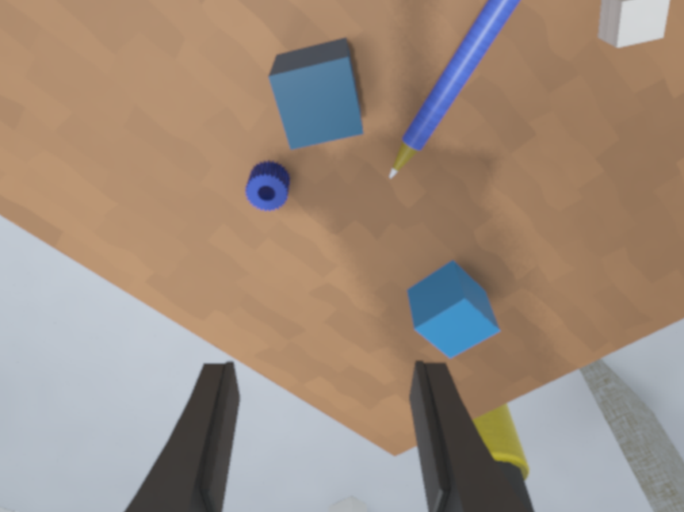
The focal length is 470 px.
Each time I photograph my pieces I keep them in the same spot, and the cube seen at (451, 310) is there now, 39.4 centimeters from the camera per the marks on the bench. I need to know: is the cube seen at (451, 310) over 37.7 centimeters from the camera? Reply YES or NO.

YES.

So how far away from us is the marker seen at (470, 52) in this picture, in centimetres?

30.2 centimeters.

